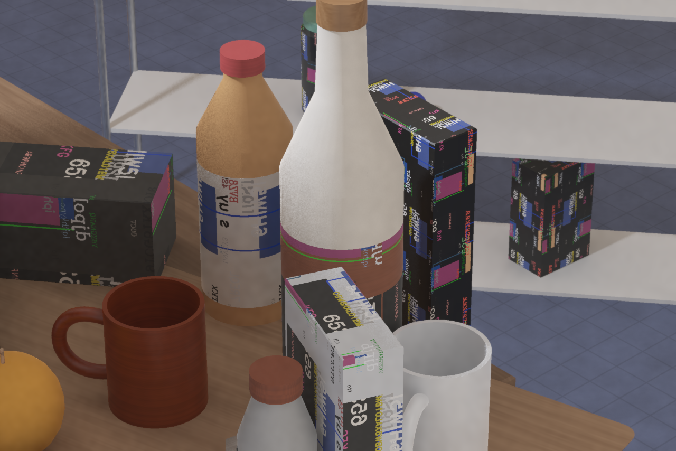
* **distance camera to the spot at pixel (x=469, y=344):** 1.39 m
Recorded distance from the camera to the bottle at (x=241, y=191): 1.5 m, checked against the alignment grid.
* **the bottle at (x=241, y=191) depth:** 1.5 m
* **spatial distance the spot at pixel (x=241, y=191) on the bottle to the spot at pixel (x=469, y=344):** 0.2 m
